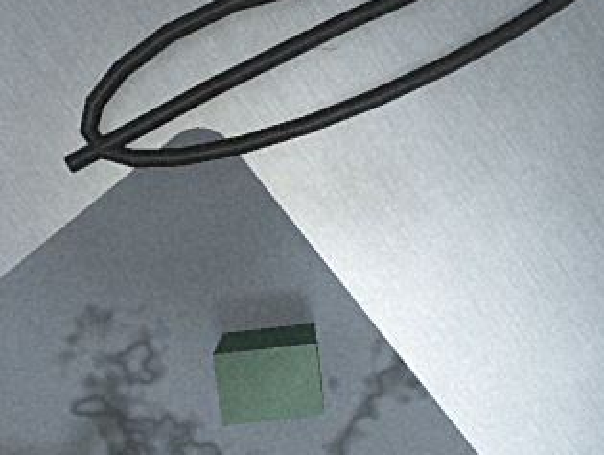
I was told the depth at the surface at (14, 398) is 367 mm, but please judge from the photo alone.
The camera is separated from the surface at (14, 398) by 249 mm.
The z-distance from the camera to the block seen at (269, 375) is 220 mm.
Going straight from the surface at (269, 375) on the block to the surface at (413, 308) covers 56 mm.
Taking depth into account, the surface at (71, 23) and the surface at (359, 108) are 93 mm apart.
